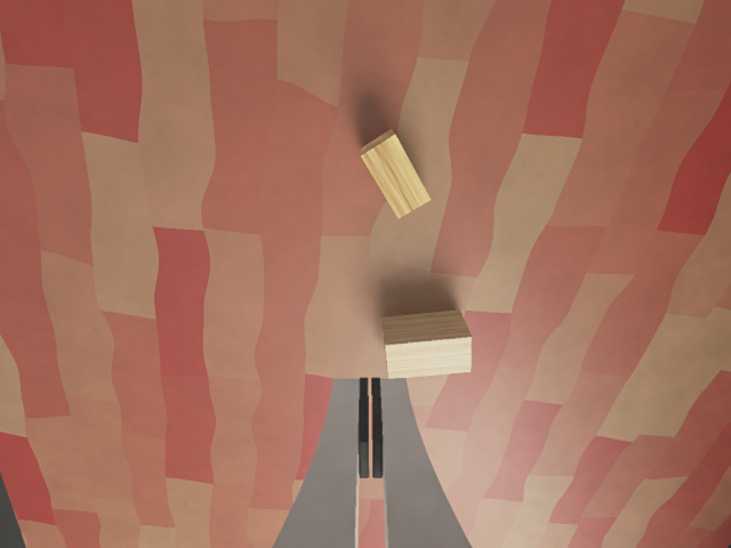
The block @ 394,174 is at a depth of 31.8 centimetres.
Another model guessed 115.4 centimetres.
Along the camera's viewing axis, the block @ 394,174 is 31.8 centimetres out.
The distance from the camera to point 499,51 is 31.3 centimetres.
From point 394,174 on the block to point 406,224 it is 6.5 centimetres.
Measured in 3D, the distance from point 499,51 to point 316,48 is 14.1 centimetres.
